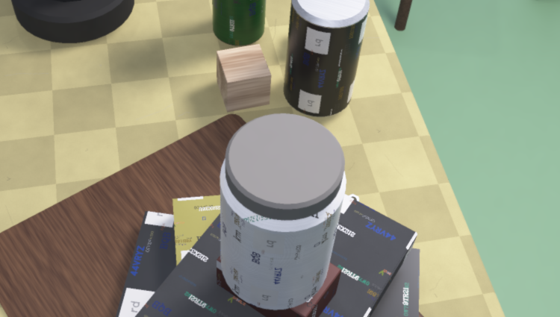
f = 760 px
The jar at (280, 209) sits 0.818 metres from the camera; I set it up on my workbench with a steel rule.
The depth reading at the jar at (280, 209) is 0.818 metres.
